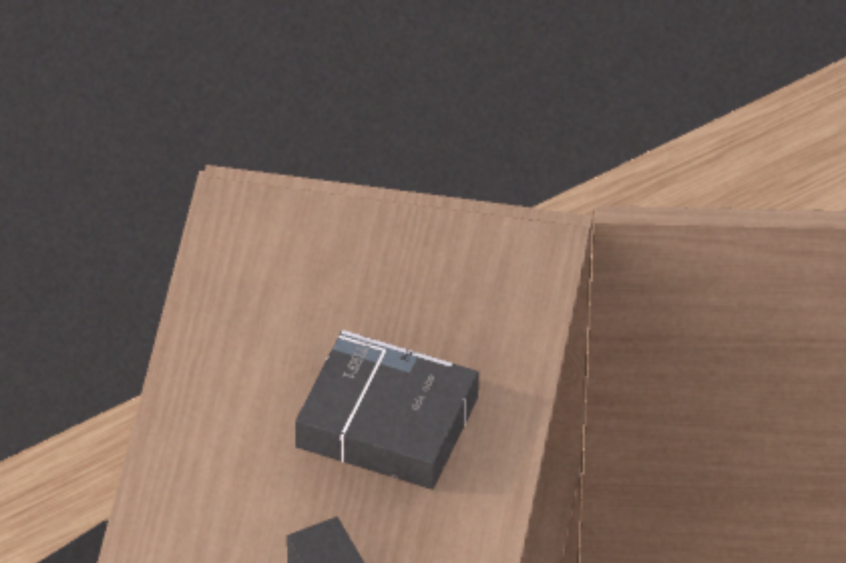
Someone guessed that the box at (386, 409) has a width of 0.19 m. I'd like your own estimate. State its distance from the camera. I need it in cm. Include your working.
Real size ~ 9.3 cm
Opposite edges: (312, 386), (460, 432)
Apparent size = sqrt((460 - 312)**2 + (432 - 386)**2) = 155 px
Focal length ~ 5790 px
Depth = focal length * real size / apparent size = 5790 * 9.3 / 155 = 347.4 cm
